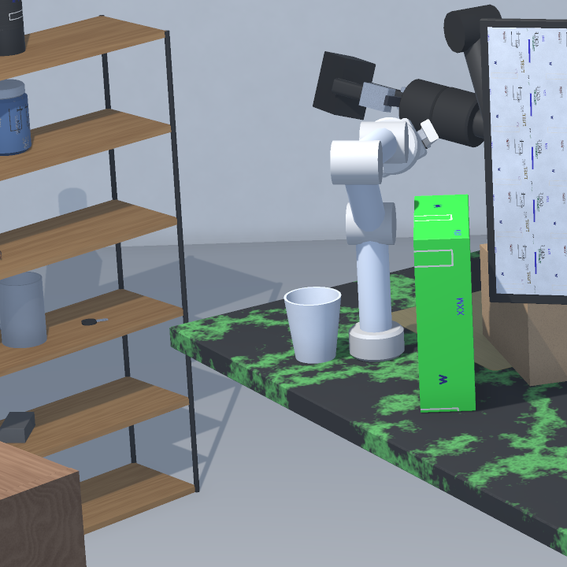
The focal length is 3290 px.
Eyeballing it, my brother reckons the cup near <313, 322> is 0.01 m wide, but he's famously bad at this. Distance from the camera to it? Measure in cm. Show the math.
Actual span: about 6.0 cm
Edges: (289, 325), (338, 325)
Span in pixels = 338 - 289 = 49 px
Distance = focal length * actual span / span in pixels = 3290 * 6.0 / 49 = 402.9 cm
